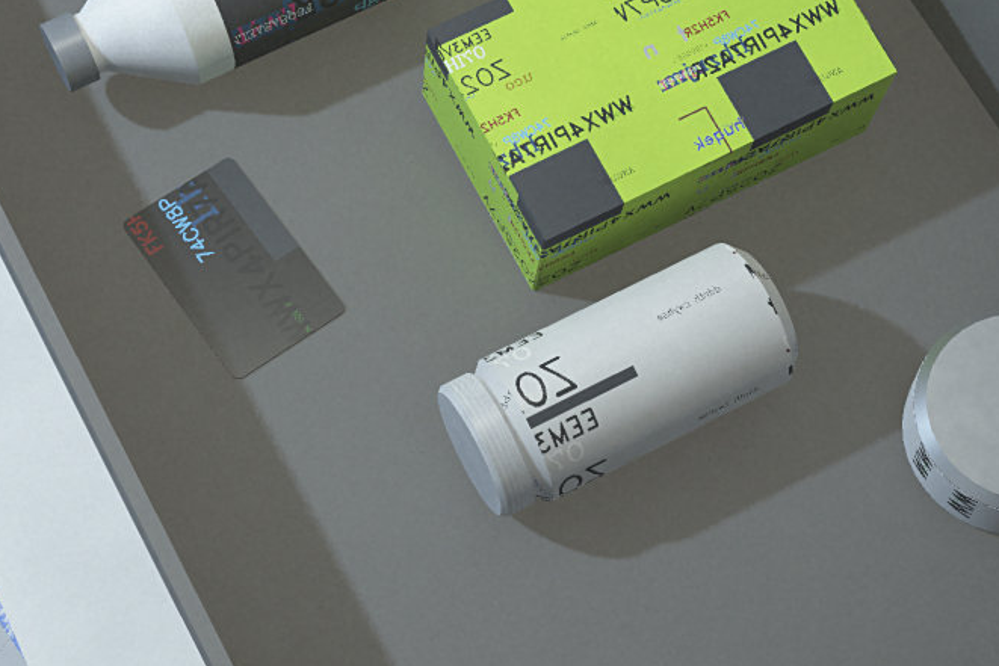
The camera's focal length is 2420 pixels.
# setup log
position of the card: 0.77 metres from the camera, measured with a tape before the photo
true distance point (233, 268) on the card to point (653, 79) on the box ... 0.15 metres
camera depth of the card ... 0.77 metres
